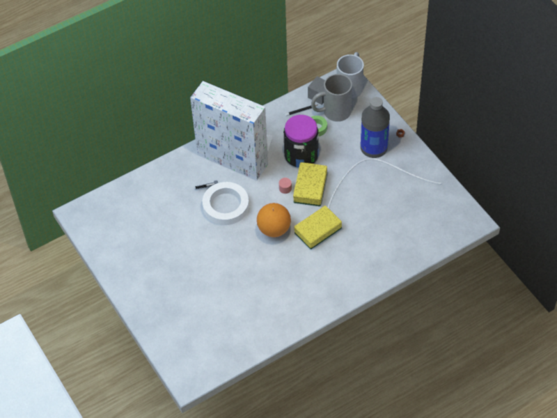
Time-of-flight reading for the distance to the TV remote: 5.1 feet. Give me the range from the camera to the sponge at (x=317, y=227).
around 10.3 feet
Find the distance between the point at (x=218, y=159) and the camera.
around 10.7 feet
